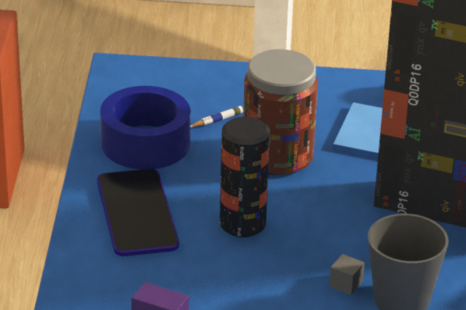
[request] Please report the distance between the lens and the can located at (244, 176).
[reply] Its depth is about 206 cm.
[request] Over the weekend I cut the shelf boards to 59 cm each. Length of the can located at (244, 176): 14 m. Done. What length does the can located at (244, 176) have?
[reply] Roughly 14 cm. The 14 m figure must have the wrong number or unit.
